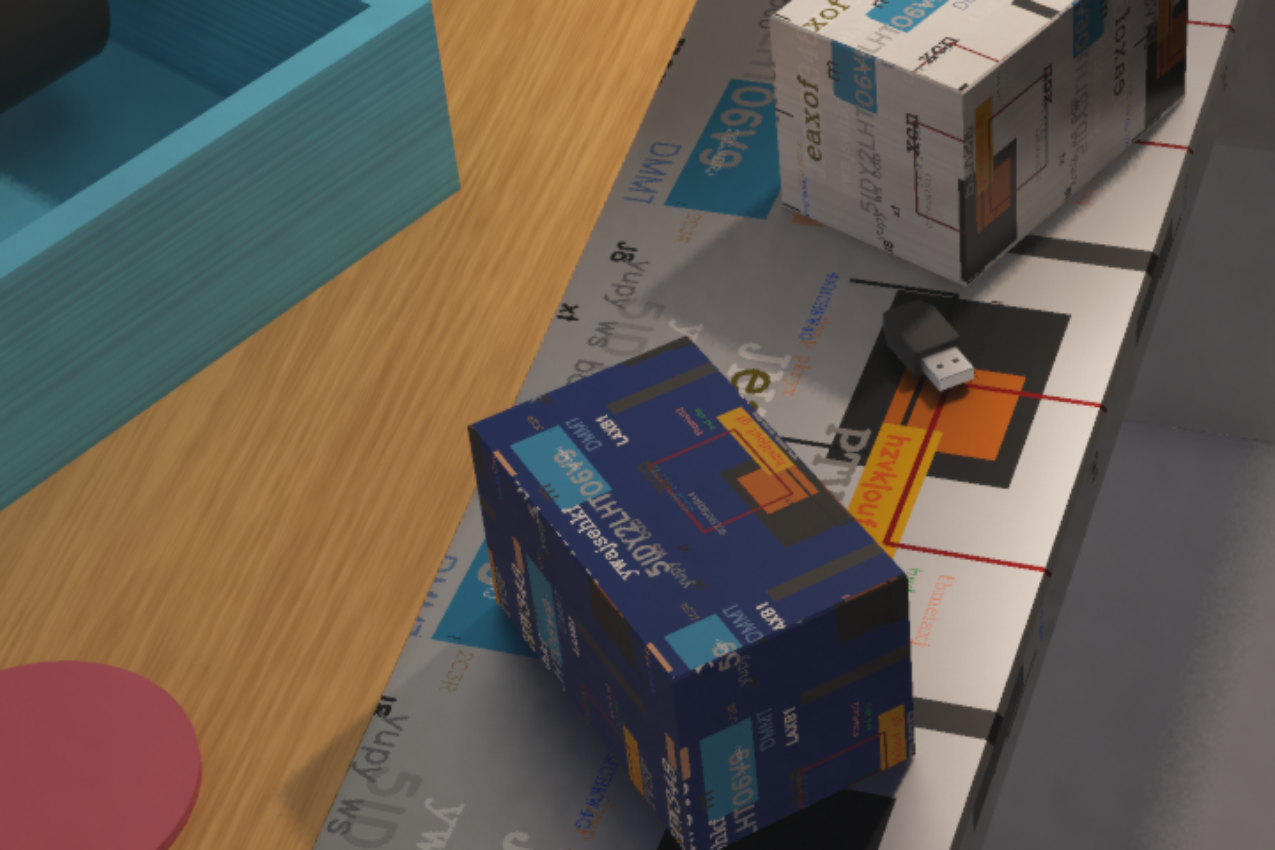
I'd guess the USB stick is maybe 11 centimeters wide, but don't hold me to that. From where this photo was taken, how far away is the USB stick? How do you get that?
Real size ~ 1.9 cm
Opposite edges: (906, 364), (951, 326)
Size in the image = sqrt((951 - 906)**2 + (364 - 326)**2) = 59 px
Focal length ~ 3070 px
Distance = focal length * real size / size in the image = 3070 * 1.9 / 59 = 98.9 cm
